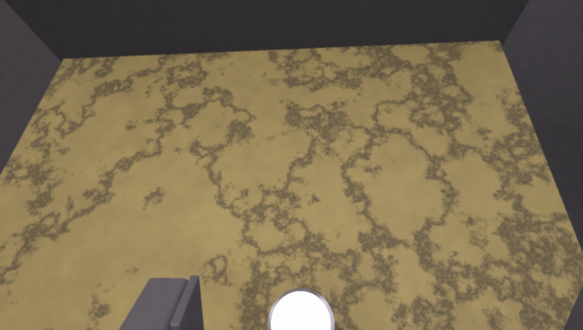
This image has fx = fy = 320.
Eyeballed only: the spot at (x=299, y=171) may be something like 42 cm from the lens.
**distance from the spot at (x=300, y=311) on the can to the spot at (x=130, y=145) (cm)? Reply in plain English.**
They're about 44.9 centimetres apart.

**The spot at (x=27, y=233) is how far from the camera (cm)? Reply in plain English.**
About 52.4 centimetres from the camera.

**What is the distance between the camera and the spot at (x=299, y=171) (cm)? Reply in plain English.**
Its depth is about 53.3 centimetres.

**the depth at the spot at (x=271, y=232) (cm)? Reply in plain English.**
I'd say 48.7 centimetres.

